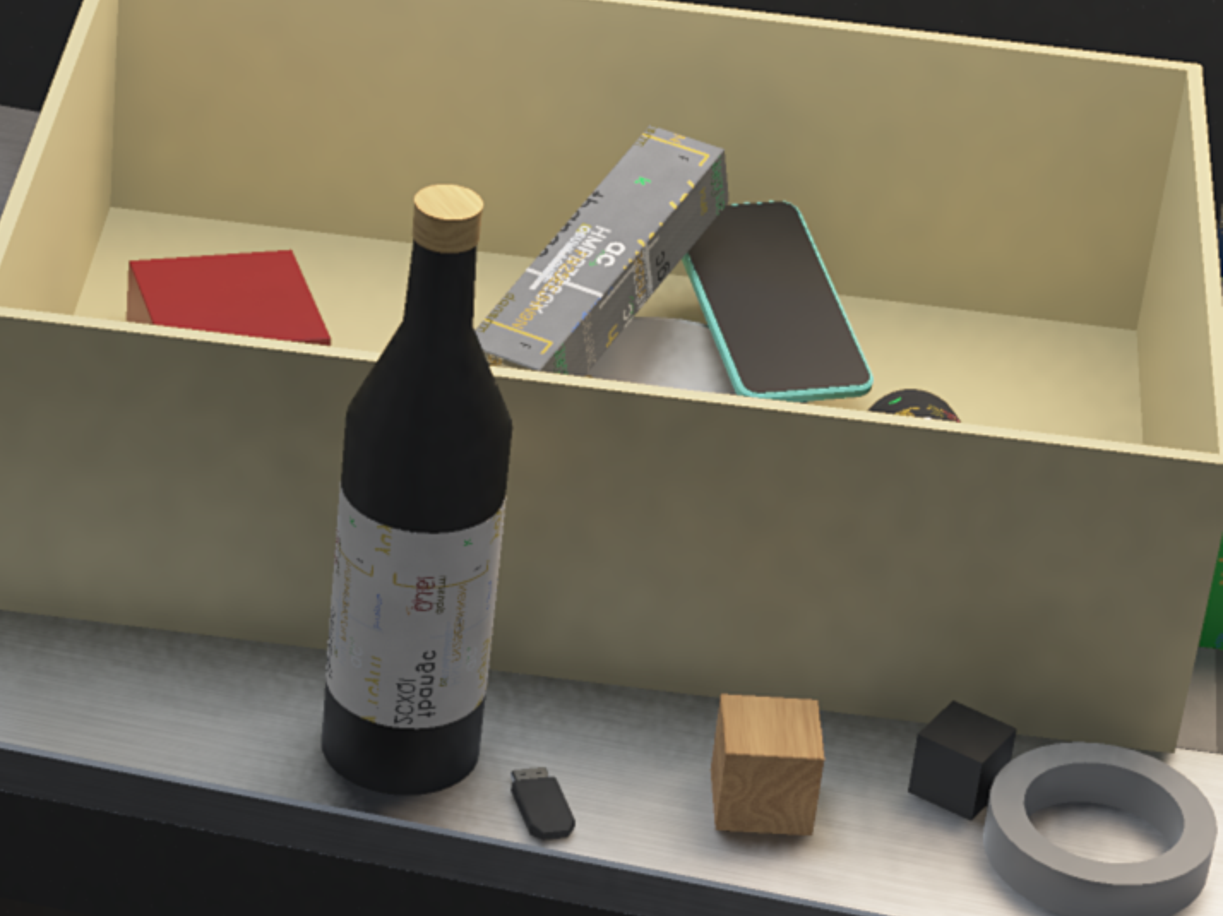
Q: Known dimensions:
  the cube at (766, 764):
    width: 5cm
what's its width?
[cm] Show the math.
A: Physical size = 5.0 cm, as given
There's nothing to calculate: the width is 5.0 cm.
